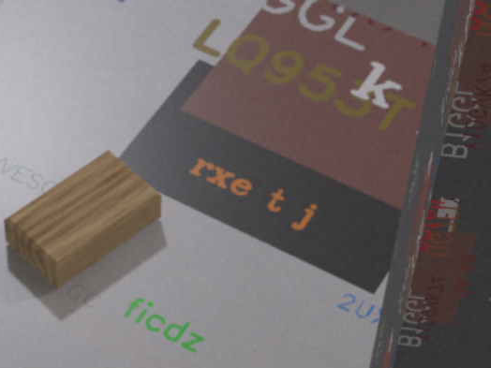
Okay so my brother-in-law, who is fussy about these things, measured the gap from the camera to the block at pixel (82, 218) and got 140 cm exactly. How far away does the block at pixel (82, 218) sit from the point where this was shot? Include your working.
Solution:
Depth = 140.0 cm (as stated)
Answer: 140.0 cm
